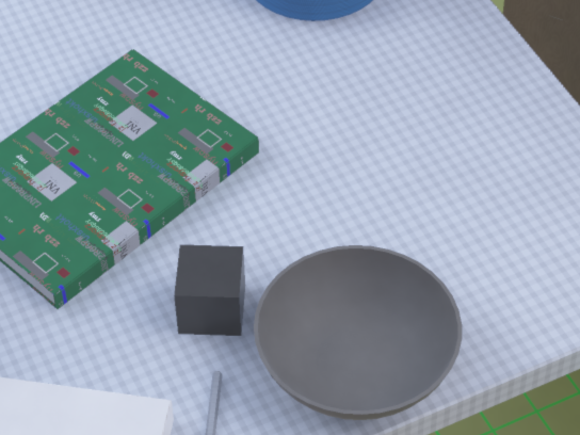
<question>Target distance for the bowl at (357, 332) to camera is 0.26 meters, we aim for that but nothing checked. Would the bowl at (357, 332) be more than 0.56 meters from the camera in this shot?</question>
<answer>yep</answer>
